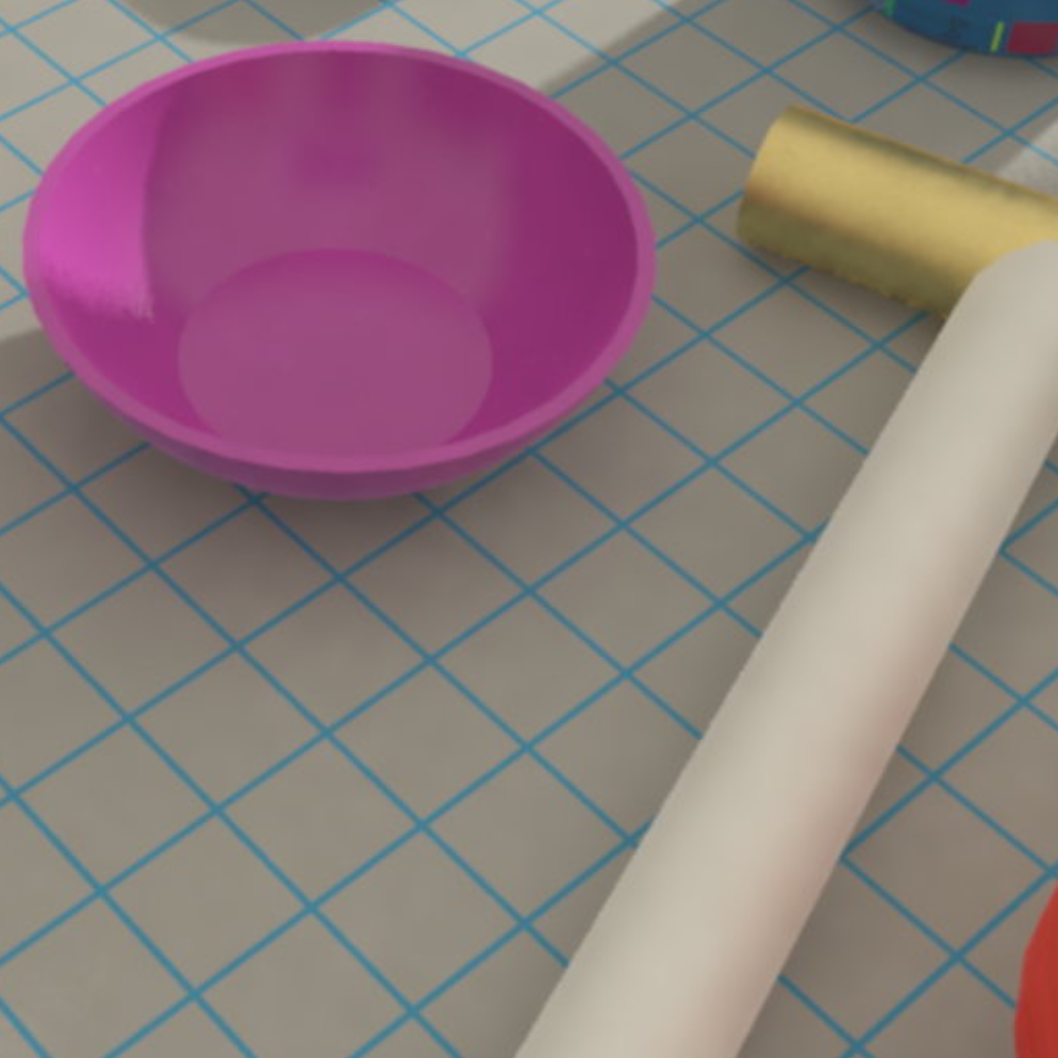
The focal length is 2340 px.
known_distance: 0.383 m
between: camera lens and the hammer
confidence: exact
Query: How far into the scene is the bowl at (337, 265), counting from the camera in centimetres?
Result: 48.4
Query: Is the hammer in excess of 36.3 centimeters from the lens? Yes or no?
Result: yes
